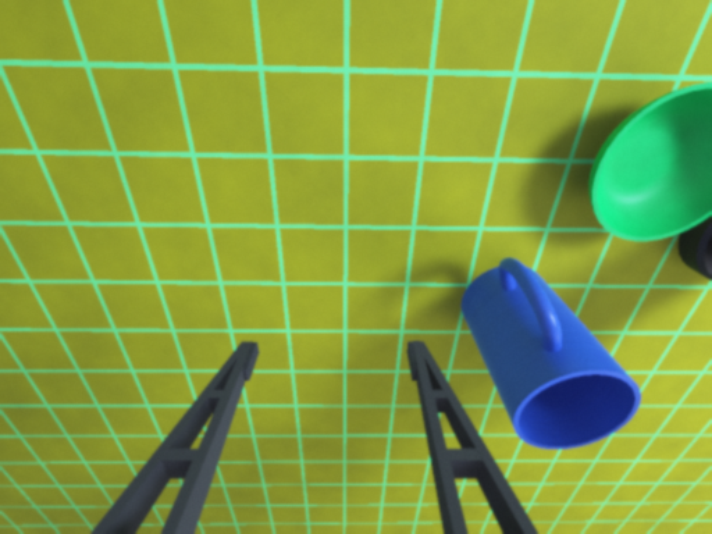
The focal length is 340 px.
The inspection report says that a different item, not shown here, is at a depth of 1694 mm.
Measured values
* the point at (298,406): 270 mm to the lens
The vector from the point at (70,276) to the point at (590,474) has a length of 453 mm.
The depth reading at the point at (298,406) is 270 mm.
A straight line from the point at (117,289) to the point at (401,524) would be 364 mm long.
